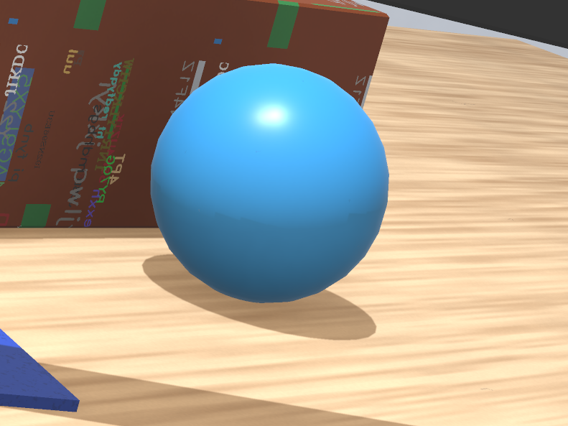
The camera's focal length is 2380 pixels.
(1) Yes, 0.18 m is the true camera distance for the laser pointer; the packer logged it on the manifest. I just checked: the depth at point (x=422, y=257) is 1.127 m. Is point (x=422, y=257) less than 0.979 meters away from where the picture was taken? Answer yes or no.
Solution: No
